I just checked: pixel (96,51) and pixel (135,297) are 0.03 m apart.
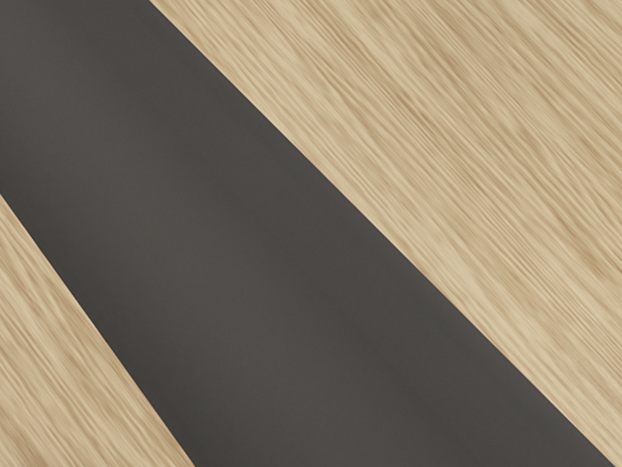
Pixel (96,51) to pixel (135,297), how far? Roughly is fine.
0.03 m
